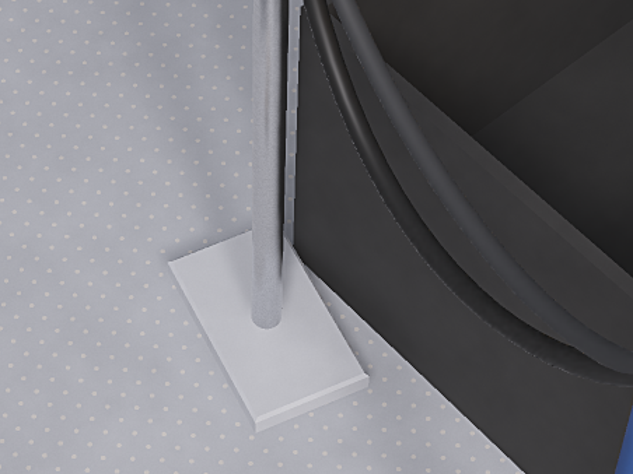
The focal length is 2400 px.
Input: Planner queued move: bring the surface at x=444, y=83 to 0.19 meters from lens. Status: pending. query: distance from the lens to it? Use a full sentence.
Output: In camera coordinates, the surface at x=444, y=83 has a depth of 1.34 meters.
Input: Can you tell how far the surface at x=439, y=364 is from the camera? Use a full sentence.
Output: In camera coordinates, the surface at x=439, y=364 has a depth of 1.3 meters.
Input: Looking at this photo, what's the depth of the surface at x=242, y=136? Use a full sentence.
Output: Relative to the camera, the surface at x=242, y=136 sits at a depth of 1.41 meters.
